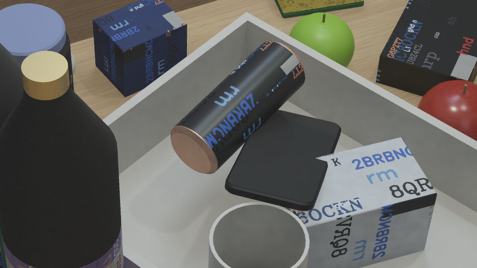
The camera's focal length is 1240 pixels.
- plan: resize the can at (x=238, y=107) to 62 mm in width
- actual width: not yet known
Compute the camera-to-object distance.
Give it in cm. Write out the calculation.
Real span ~ 5.2 cm
Edges: (217, 85), (259, 127)
Span in the image = sqrt((259 - 217)**2 + (127 - 85)**2) = 59 px
Depth = focal length * real span / span in the image = 1240 * 5.2 / 59 = 109.3 cm
